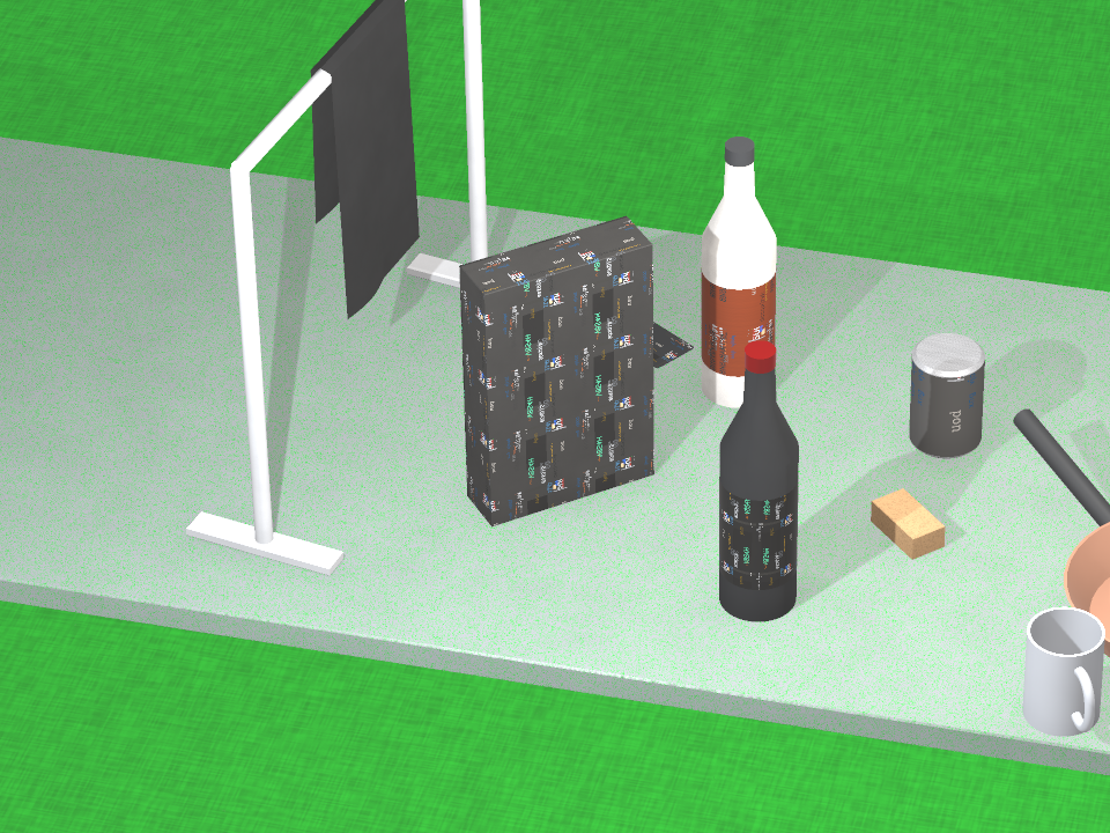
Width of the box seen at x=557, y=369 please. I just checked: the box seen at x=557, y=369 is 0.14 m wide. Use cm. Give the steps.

Real span ≈ 14.0 cm (given)
Answer: 14.0 cm
